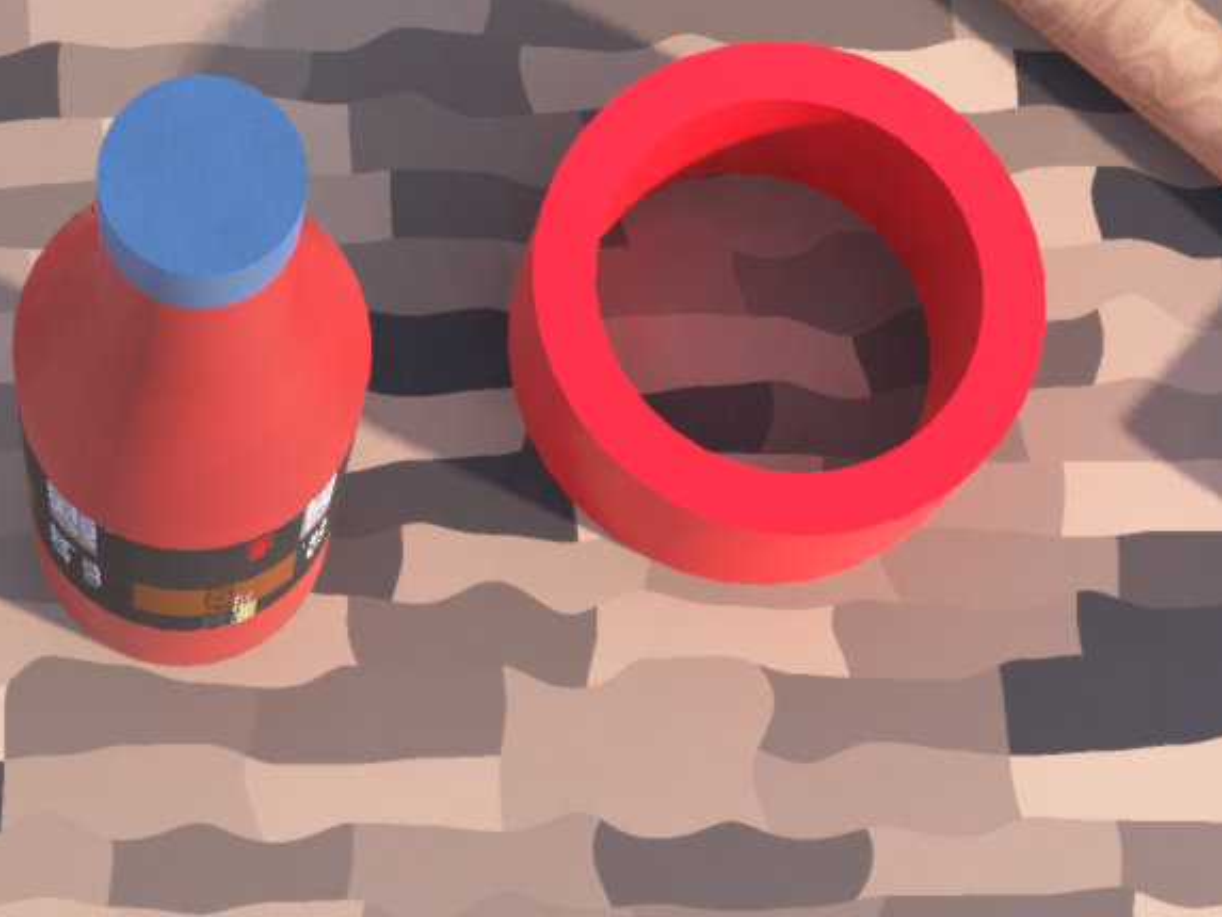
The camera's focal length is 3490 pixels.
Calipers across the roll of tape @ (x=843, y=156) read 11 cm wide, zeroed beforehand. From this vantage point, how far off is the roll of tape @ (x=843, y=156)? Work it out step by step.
Physical size ~ 11.0 cm (your figure)
Edge pixels: (575, 502), (961, 116)
Apparent size = sqrt((961 - 575)**2 + (502 - 116)**2) = 546 px
Distance = focal length * physical size / apparent size = 3490 * 11.0 / 546 = 70.3 cm
